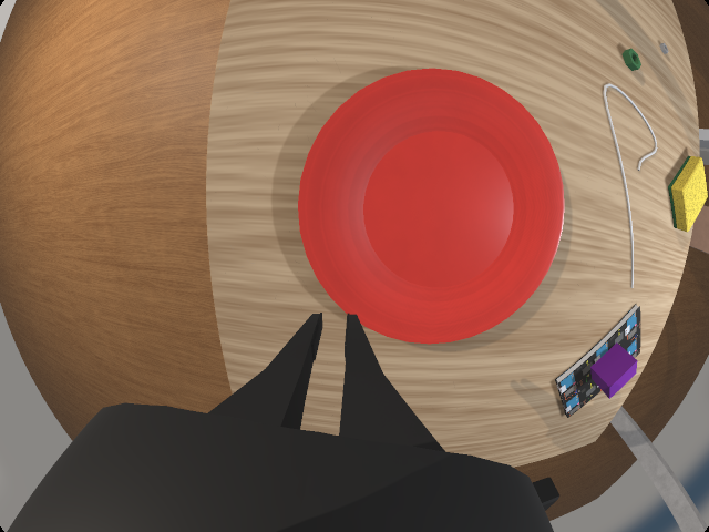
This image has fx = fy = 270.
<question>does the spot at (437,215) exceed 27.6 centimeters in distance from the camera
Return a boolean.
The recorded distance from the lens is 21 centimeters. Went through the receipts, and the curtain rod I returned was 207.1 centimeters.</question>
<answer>false</answer>
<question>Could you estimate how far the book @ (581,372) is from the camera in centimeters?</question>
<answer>25.8</answer>
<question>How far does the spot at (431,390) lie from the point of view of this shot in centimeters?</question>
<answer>27.3</answer>
